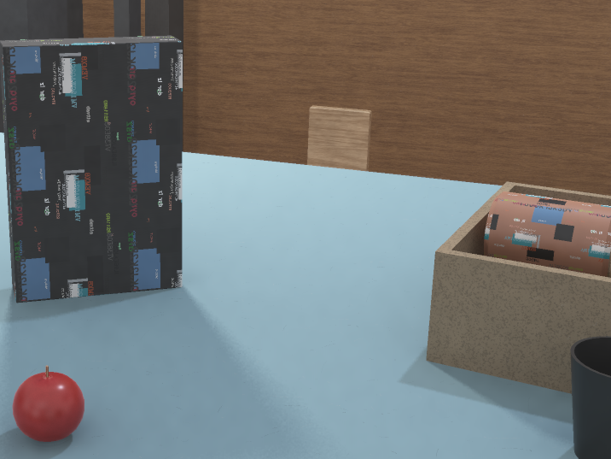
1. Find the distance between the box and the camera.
115.4cm
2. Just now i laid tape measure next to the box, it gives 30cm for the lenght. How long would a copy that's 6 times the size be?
180cm
